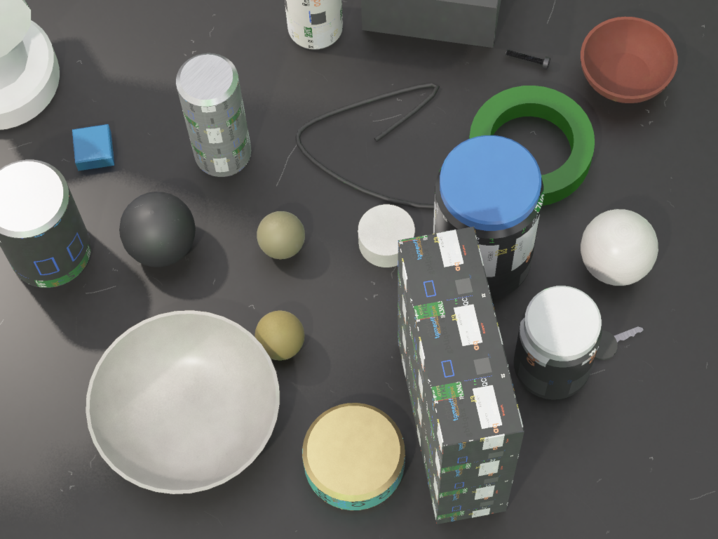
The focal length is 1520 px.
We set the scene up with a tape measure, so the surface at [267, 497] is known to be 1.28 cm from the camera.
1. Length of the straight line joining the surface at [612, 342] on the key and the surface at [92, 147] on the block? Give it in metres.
approx. 0.5 meters
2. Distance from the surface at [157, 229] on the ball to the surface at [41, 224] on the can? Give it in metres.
approx. 0.1 meters
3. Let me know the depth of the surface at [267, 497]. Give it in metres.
It looks closer to 1.28 meters, so I'd double-check that 1.28 cm.
